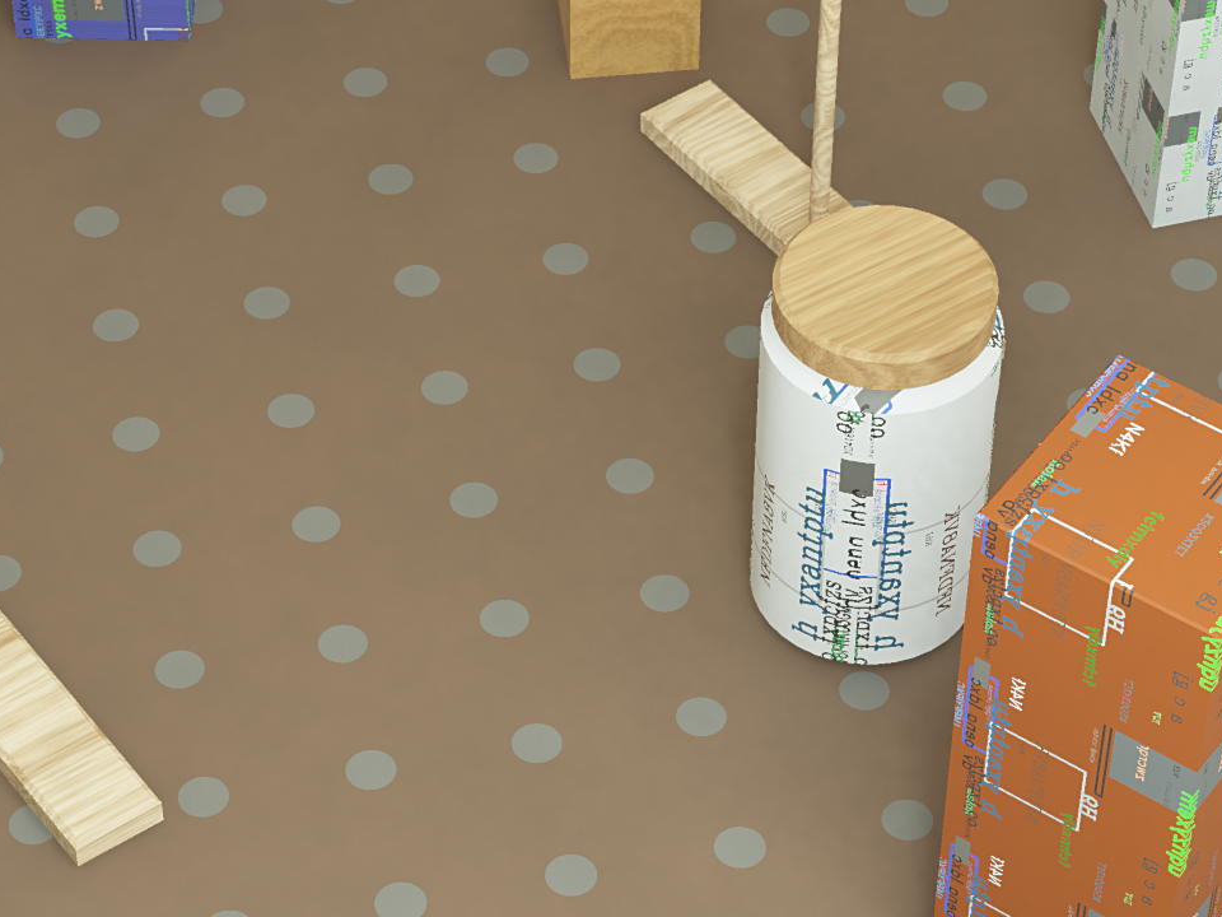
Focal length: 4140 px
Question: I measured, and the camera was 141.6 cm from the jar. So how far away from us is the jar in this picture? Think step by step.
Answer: Distance from the camera ~ 141.6 cm, as given
Answer: 141.6 cm
